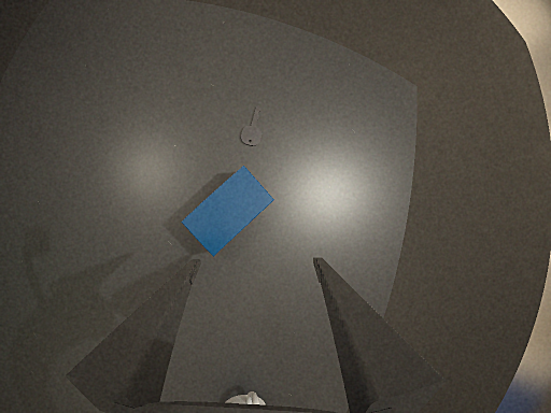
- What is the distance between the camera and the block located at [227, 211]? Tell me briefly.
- 10.9 inches from the camera.
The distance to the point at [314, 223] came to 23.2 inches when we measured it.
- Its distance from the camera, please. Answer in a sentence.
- The stated value is 23.2 inches.
